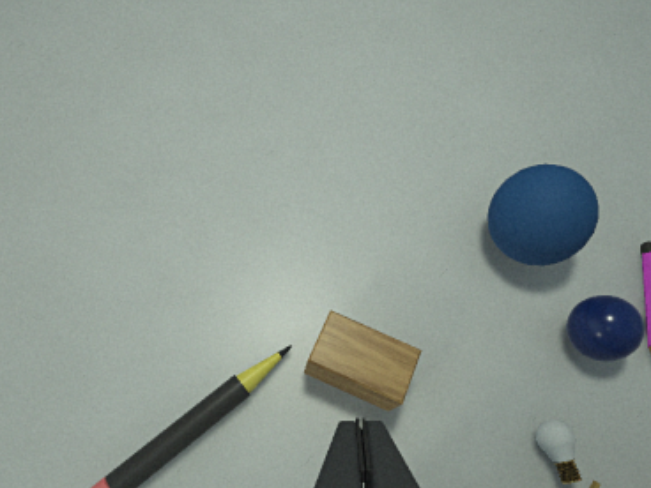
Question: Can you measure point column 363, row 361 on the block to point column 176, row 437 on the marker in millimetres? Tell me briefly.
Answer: Straight line: 113 mm.

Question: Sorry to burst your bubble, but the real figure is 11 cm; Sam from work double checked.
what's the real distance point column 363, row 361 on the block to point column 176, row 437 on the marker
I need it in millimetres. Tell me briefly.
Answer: The stated value is 110 mm.

